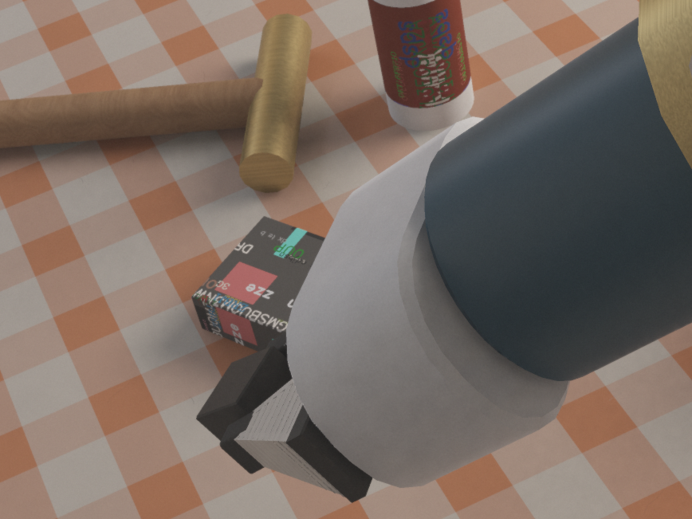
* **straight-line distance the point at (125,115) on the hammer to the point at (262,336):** 7 in.
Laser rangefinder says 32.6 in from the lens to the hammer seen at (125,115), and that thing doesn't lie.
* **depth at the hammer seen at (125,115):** 32.6 in.
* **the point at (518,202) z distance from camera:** 13.8 in.
